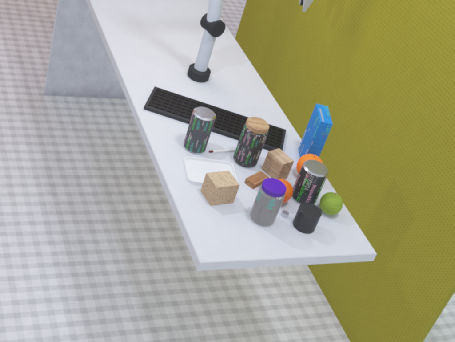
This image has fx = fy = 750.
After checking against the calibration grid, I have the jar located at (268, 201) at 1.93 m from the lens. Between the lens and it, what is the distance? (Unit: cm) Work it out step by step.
Depth = 193.0 cm, as given
There's nothing to calculate: the depth is 193.0 cm.
